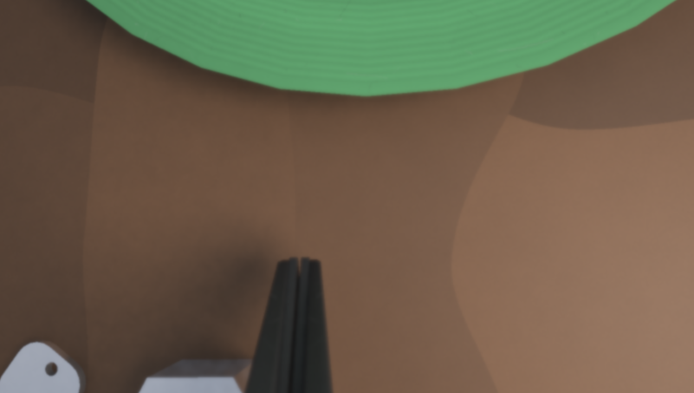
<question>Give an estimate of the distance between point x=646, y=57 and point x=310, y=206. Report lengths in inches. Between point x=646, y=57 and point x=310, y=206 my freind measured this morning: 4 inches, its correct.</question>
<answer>4</answer>
